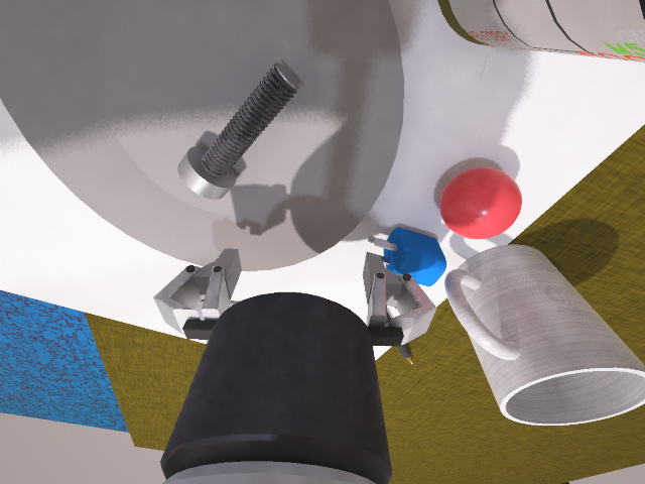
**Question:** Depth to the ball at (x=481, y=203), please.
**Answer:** ~14.4 cm.

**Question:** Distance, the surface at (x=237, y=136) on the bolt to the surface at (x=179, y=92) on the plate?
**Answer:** ~4.5 cm.

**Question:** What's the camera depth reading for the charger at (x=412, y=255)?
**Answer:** ~17.5 cm.

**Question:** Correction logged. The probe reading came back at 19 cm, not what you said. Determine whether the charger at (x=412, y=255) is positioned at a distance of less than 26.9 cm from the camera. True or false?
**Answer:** True.

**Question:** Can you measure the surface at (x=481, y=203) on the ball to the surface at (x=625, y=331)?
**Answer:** ~29 cm.

